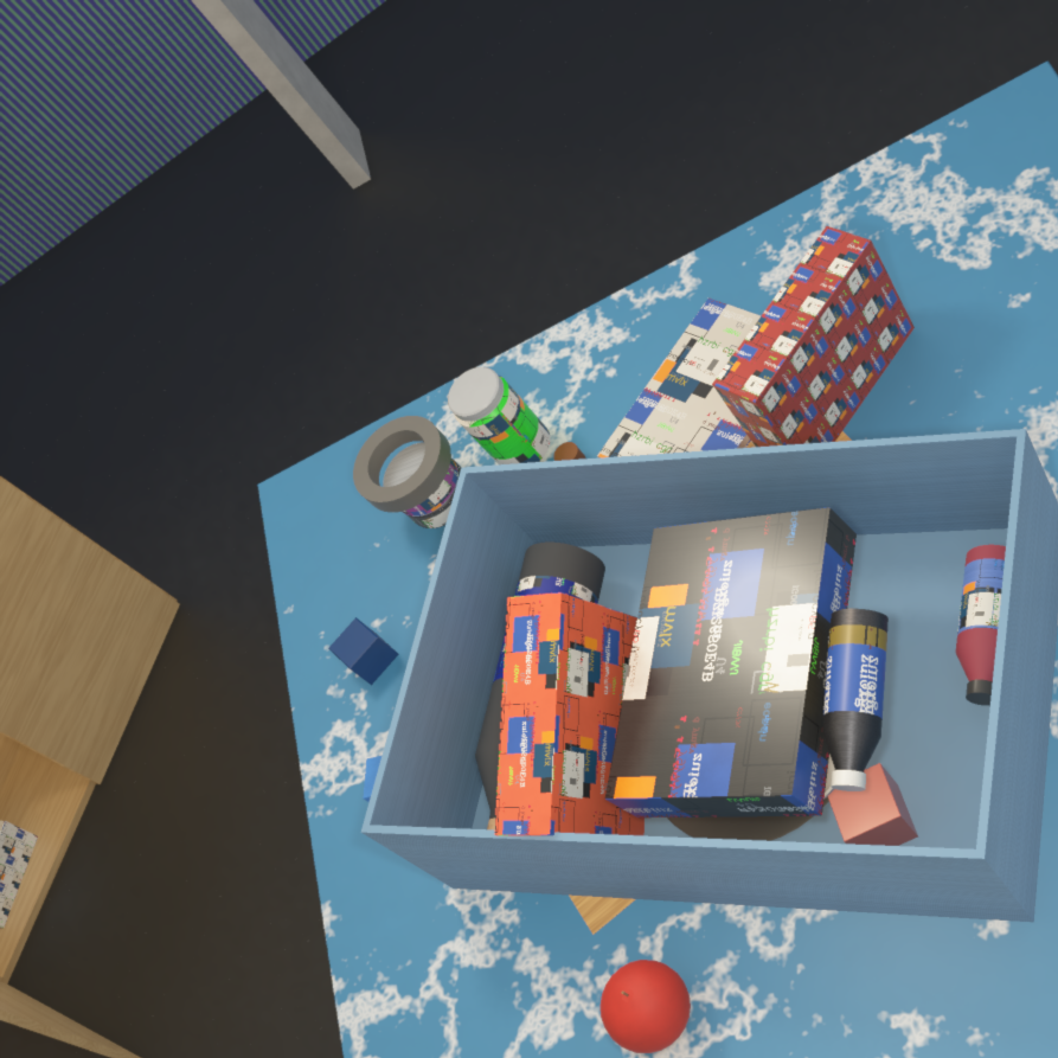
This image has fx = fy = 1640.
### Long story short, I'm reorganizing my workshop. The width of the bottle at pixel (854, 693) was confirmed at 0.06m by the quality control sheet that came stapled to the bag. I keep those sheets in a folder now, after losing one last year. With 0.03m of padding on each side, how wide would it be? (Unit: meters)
0.12m

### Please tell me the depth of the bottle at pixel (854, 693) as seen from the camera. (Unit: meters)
1.7m

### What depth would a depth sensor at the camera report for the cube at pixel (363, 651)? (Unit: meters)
2.16m

